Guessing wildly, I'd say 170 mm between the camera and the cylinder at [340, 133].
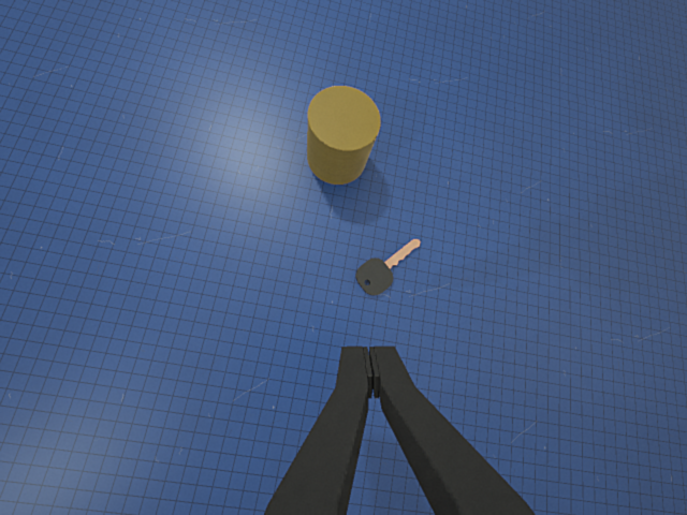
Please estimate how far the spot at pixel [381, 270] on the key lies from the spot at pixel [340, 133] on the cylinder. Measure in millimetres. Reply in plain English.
Straight-line distance, the spot at pixel [381, 270] on the key to the spot at pixel [340, 133] on the cylinder: 89 mm.
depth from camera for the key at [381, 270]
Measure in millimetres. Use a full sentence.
The camera is separated from the key at [381, 270] by 191 mm.
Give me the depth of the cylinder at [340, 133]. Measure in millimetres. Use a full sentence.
The camera is separated from the cylinder at [340, 133] by 163 mm.
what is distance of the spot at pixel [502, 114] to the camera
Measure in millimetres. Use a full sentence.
The camera sees the spot at pixel [502, 114] at a depth of 236 mm.
